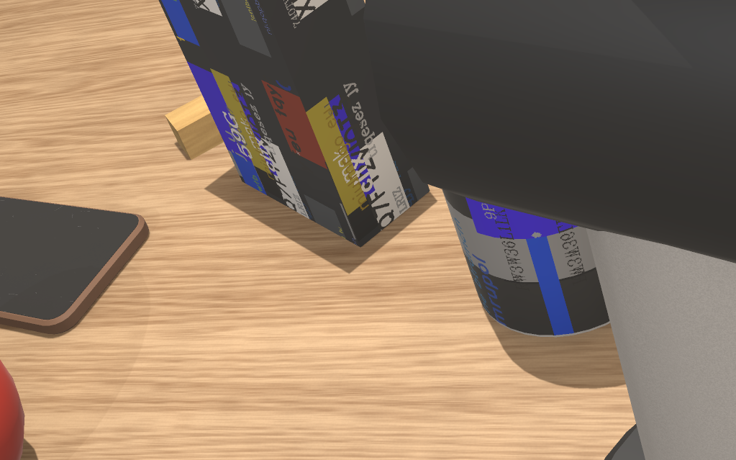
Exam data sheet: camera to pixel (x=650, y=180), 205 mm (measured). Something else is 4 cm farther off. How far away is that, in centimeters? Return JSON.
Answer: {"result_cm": 24.5}
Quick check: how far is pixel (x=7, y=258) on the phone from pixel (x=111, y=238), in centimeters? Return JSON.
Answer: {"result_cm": 4.9}
